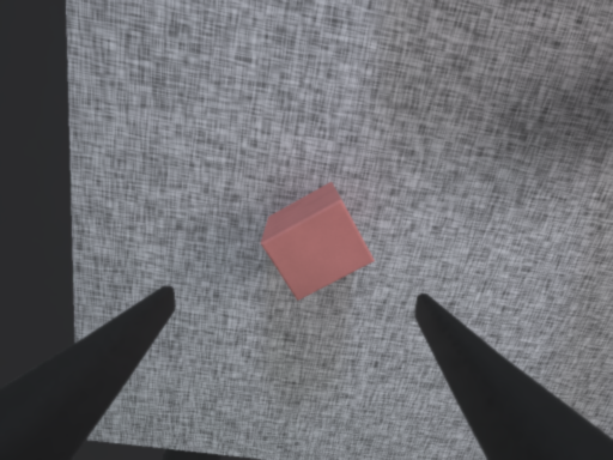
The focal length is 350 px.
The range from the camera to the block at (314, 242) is 7.5 inches.
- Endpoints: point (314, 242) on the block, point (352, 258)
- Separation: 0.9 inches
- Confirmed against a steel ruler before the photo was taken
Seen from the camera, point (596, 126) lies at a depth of 8.9 inches.
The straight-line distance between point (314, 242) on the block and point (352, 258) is 0.9 inches.
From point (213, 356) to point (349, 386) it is 4.4 inches.
